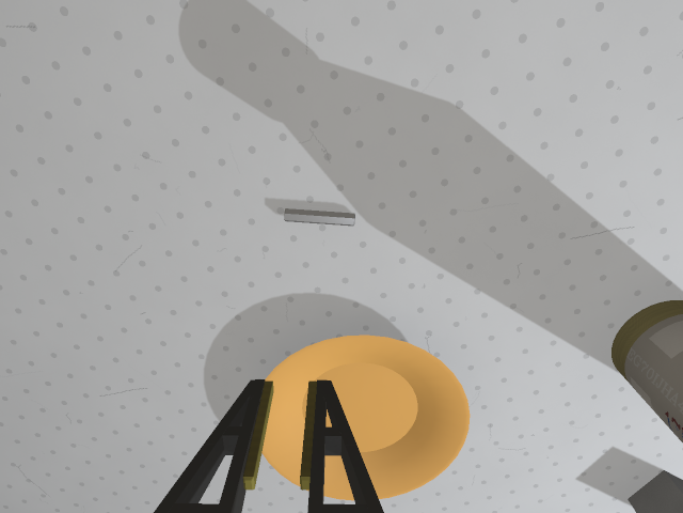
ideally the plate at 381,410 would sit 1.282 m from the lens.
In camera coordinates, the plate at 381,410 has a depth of 0.298 m.
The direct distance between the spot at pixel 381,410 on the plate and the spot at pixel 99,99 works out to 0.252 m.
